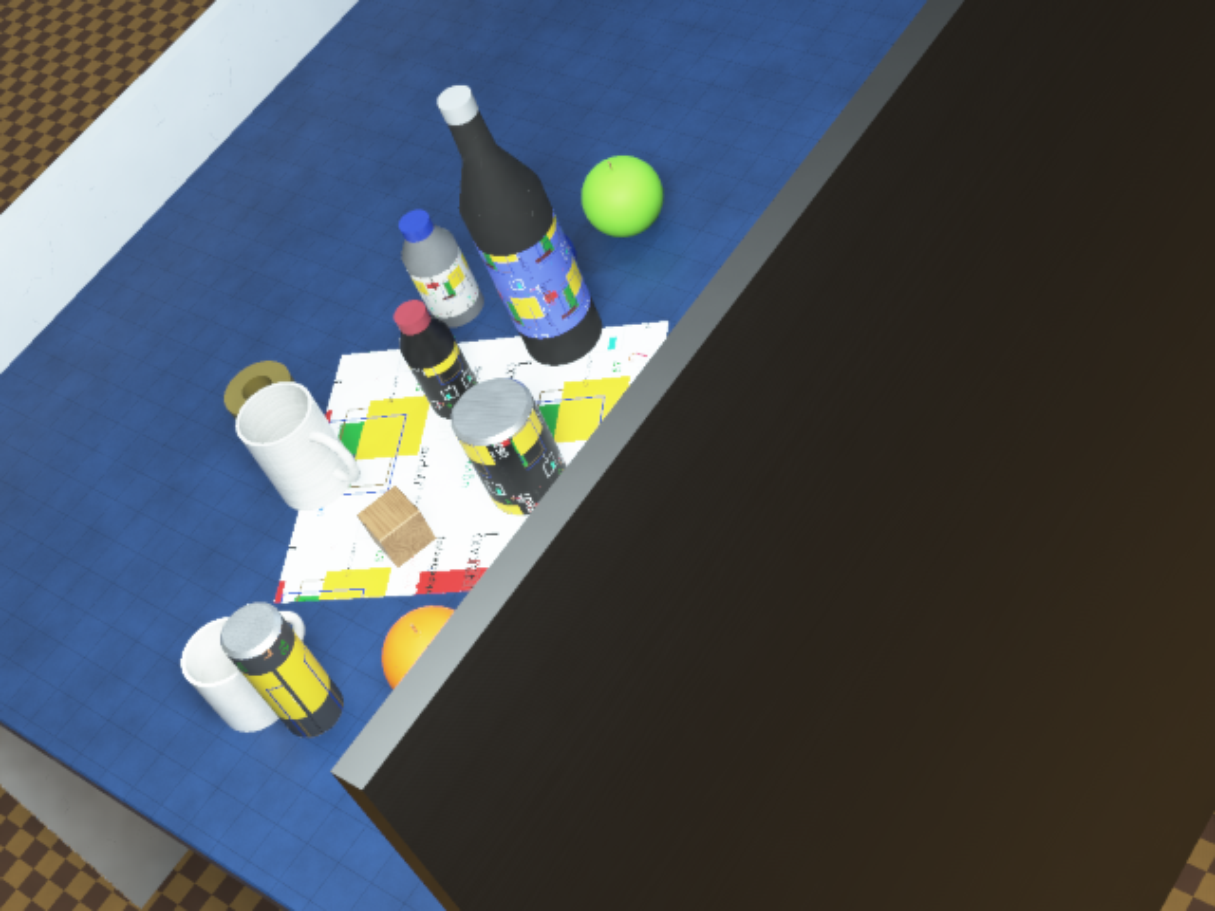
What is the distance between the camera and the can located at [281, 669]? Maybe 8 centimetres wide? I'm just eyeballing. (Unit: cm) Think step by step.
Actual size ≈ 5.1 cm
Edges: (257, 690), (308, 650)
Apparent size = √((308 - 257)² + (690 - 650)²) = 65 px
Focal length ≈ 1840 px
Depth = focal length · actual size / apparent size = 1840 · 5.1 / 65 = 144.4 cm
